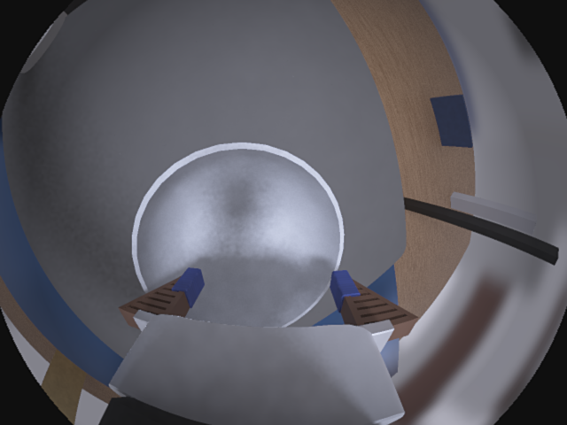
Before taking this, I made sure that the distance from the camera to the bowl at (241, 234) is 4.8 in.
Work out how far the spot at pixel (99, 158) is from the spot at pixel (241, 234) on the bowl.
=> 4.6 in
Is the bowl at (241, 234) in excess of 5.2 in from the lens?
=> no
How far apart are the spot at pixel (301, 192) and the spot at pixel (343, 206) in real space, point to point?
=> 2.3 in
